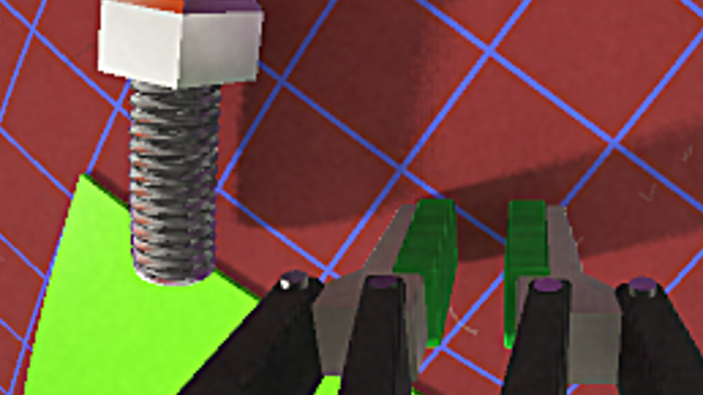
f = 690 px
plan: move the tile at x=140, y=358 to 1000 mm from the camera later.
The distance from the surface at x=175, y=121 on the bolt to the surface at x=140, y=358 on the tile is 87 mm.
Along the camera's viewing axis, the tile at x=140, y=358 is 191 mm out.
